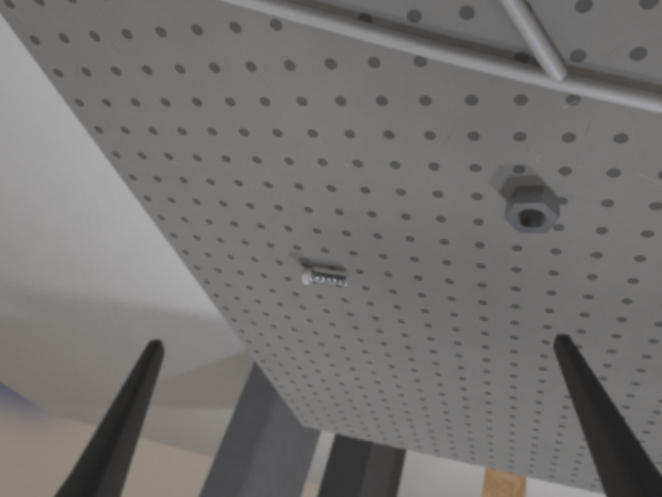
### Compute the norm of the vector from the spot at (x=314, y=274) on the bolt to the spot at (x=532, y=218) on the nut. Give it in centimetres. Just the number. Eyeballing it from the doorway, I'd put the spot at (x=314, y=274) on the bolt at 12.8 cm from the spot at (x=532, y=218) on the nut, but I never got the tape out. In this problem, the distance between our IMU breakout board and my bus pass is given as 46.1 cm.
11.3

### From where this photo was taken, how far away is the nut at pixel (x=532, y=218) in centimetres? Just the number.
19.2

